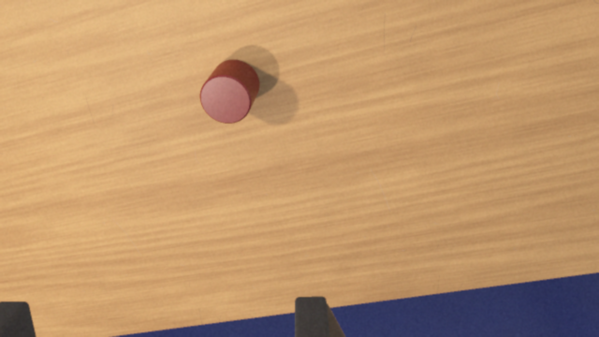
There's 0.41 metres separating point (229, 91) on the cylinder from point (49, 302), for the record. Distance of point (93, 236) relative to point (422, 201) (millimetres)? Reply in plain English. Straight line: 363 mm.
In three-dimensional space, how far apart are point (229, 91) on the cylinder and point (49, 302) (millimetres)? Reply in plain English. I get 410 mm.
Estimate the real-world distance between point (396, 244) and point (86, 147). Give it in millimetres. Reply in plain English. I get 331 mm.
